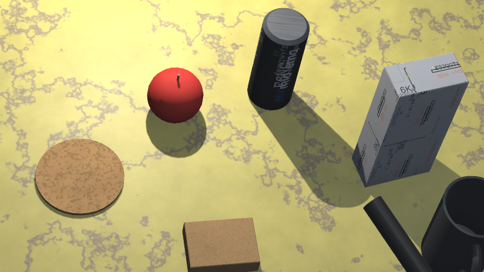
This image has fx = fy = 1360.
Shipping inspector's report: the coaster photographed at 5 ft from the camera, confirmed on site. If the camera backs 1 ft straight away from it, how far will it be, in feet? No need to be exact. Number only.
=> 6
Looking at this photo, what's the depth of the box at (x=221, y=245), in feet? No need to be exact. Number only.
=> 5
